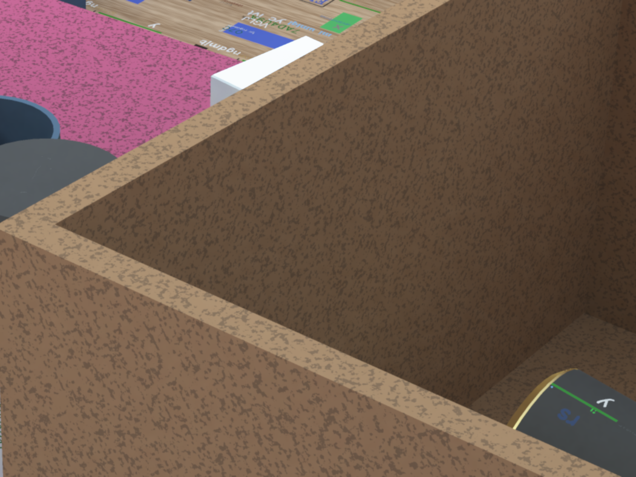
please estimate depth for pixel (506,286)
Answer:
Depth: 99.8 cm.
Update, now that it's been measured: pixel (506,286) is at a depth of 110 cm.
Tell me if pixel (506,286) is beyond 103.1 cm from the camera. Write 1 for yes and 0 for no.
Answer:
1
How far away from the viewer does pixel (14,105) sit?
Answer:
The camera is 114.1 cm from pixel (14,105).
